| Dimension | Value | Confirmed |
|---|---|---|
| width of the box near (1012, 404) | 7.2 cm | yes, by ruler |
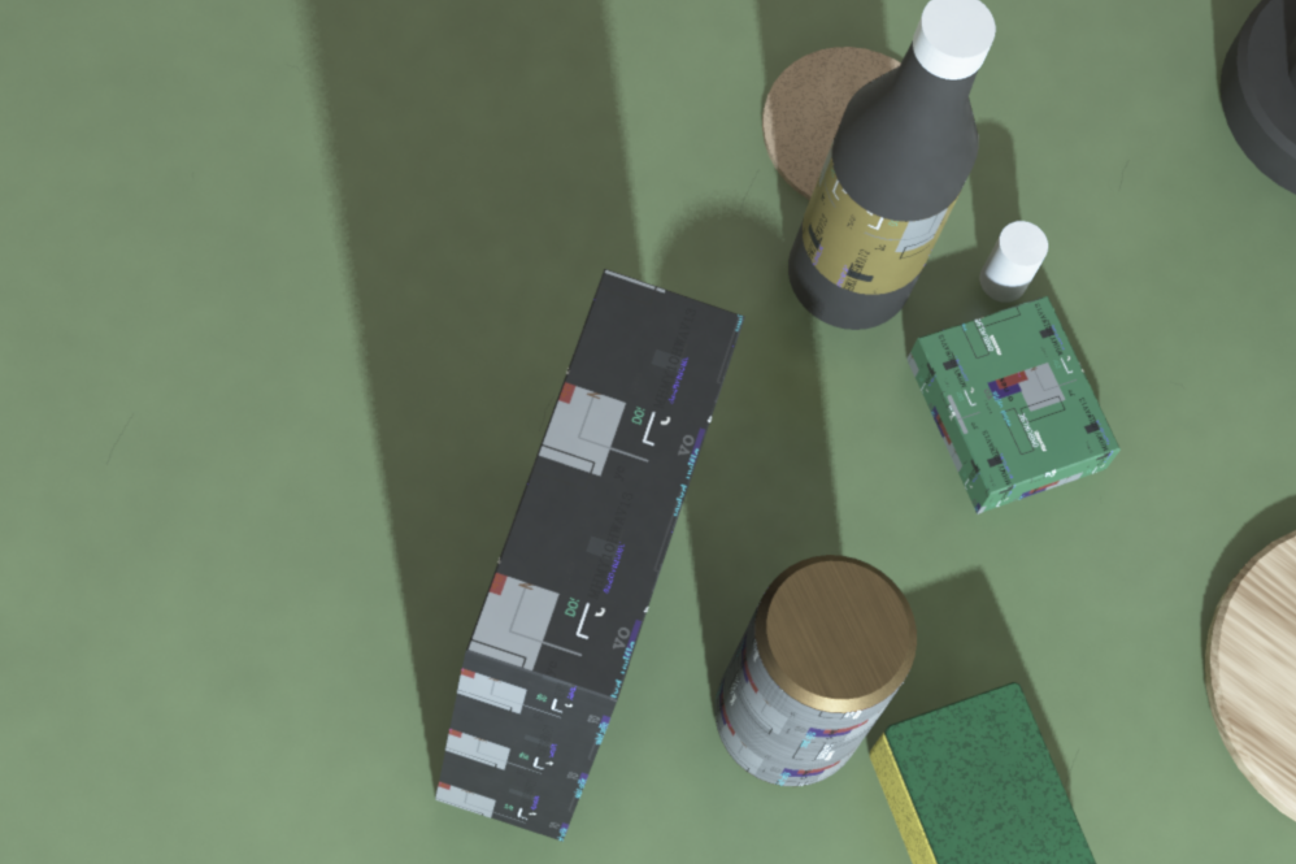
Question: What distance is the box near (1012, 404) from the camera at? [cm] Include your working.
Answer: Actual size = 7.2 cm (given)
Edge pixels: (942, 435), (1082, 371)
Apparent size = sqrt((1082 - 942)^2 + (435 - 371)^2) = 154 px
Focal length: about 2760 px
Distance = focal length * actual size / apparent size = 2760 * 7.2 / 154 = 129.0 cm
